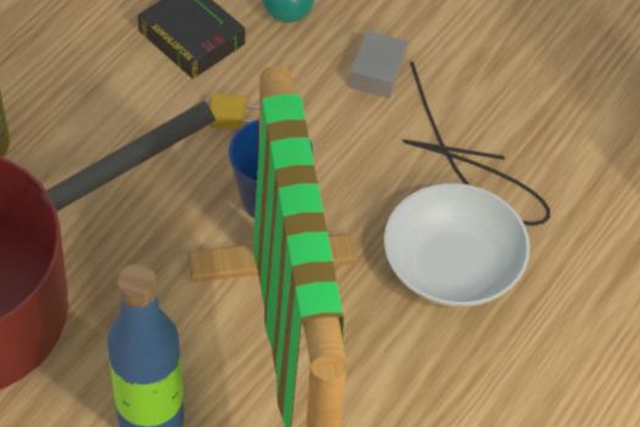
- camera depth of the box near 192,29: 1.71 m
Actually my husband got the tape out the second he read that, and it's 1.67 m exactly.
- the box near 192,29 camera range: 1.67 m
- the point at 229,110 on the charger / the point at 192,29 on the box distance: 0.11 m
